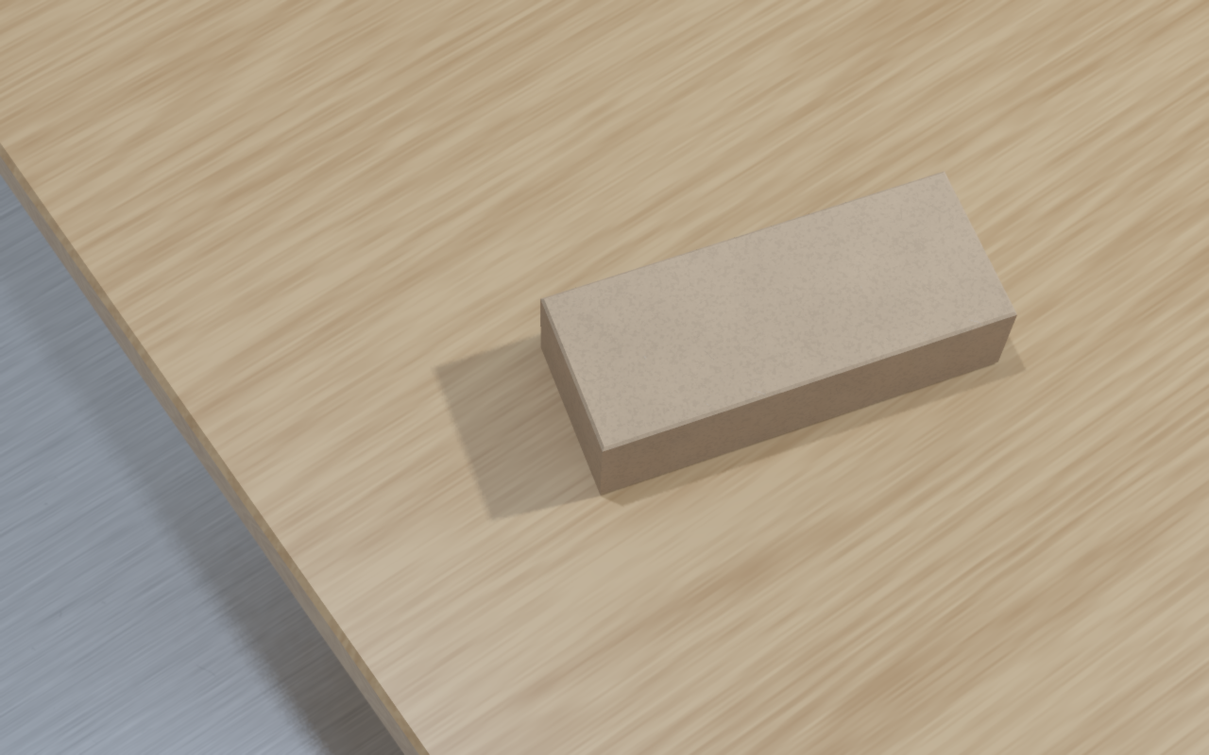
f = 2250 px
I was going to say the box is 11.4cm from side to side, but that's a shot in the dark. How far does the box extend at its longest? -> Around 12.2cm
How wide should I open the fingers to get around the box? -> Around 5.5cm
